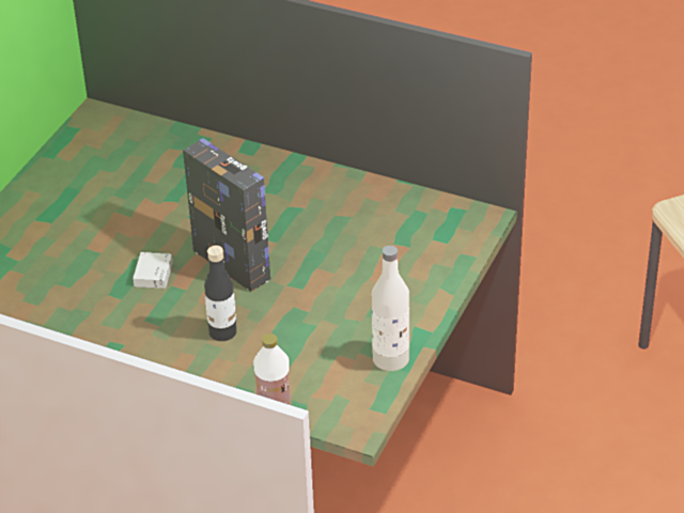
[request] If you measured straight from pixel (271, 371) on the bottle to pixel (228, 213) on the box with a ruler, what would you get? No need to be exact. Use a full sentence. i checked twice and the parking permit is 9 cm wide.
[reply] Measured point to point, pixel (271, 371) on the bottle and pixel (228, 213) on the box are 45 cm apart.
